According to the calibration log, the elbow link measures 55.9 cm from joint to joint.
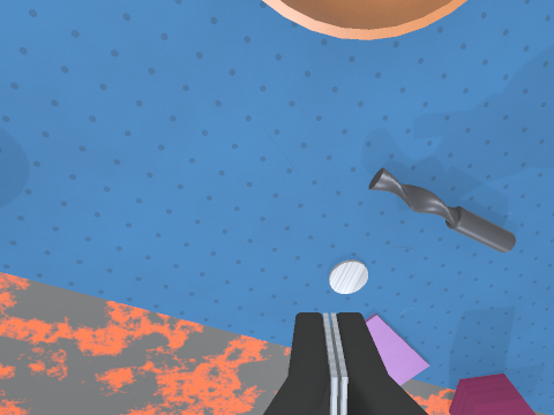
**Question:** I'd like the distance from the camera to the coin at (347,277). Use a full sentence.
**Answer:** The distance between the lens and the coin at (347,277) is 19.9 cm.

